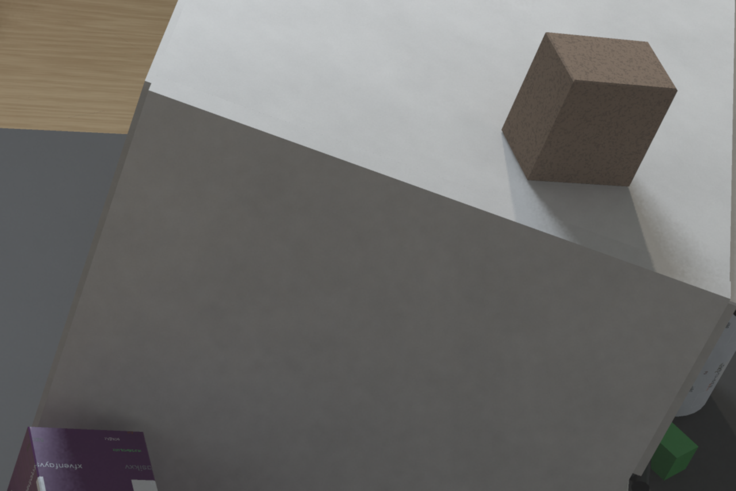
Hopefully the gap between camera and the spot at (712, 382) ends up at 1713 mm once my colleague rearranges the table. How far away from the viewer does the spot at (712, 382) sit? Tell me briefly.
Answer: 1551 mm from the camera.
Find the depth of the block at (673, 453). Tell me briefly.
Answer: 1501 mm.
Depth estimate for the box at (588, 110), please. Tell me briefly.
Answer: The camera is 1142 mm from the box at (588, 110).
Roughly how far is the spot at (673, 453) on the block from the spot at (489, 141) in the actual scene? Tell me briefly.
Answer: roughly 398 mm
